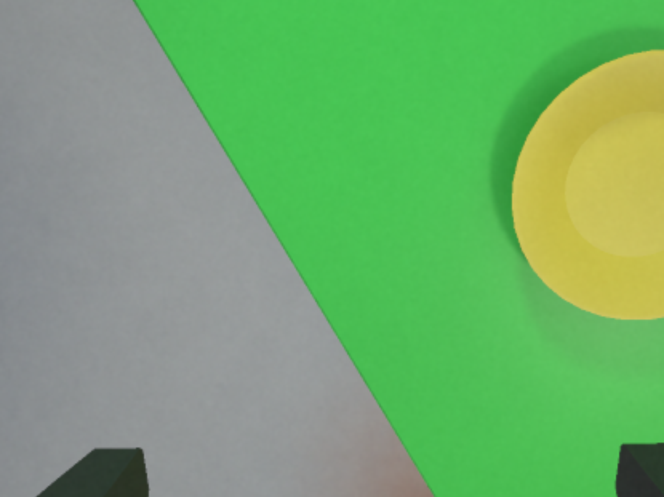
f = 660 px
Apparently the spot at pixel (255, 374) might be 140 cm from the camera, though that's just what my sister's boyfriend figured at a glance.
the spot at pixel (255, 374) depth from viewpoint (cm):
114.1
